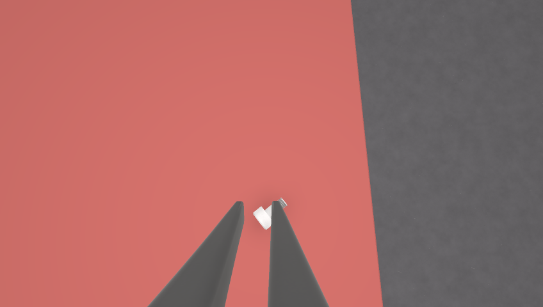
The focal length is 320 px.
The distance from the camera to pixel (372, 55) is 147.9 centimetres.
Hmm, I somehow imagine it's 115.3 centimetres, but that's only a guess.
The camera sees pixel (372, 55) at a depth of 147.9 centimetres.
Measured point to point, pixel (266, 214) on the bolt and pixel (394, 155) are 108.7 centimetres apart.
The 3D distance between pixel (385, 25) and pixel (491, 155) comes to 74.6 centimetres.
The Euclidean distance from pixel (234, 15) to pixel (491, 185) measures 134.7 centimetres.
